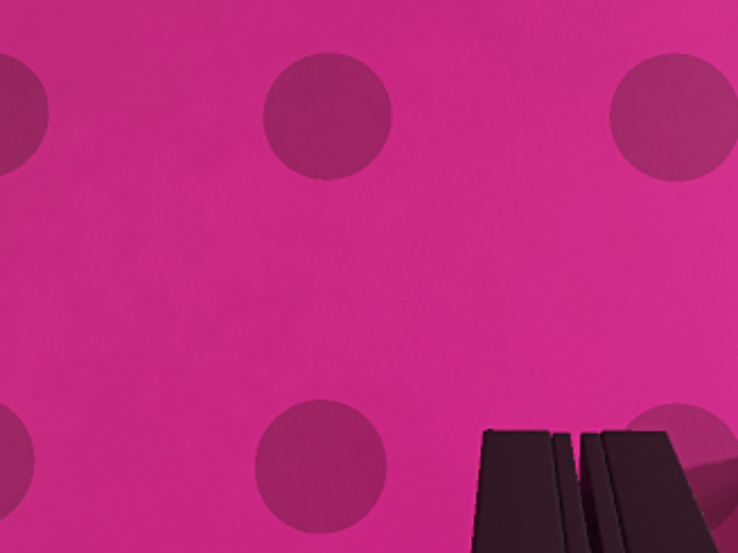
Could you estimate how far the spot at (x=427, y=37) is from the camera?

Approx. 162 millimeters

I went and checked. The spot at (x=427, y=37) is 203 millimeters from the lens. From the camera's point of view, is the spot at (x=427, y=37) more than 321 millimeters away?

No

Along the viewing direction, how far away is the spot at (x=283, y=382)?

Approx. 202 millimeters

